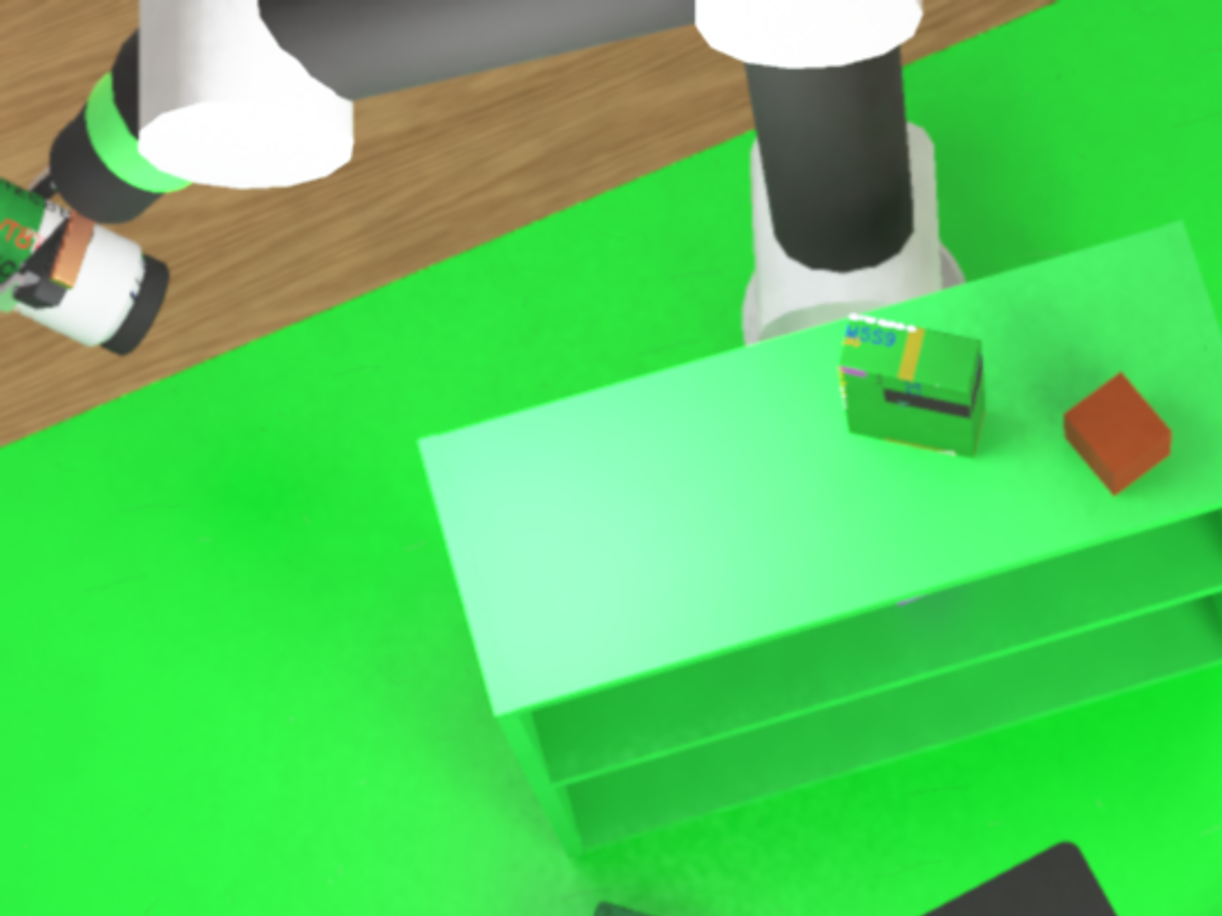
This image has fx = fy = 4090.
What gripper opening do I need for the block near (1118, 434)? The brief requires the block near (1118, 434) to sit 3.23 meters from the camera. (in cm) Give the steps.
Depth: about 204.0 cm
Edge pixels: (1083, 460), (1150, 407)
Span in pixels = sqrt((1150 - 1083)^2 + (460 - 407)^2) = 85 px
Real span = depth * span in pixels / focal length = 204.0 * 85 / 4090 = 4.2 cm
